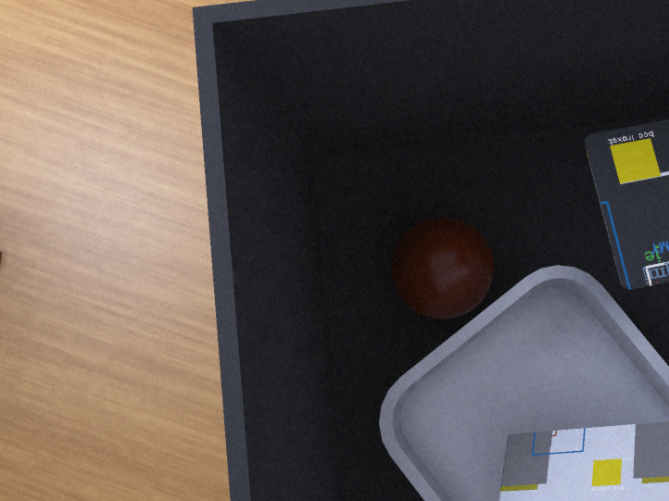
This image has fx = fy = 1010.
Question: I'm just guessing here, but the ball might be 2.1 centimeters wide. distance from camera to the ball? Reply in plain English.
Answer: Close to 39.9 centimeters.

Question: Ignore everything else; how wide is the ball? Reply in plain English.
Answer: My estimate is 4.1 centimeters.

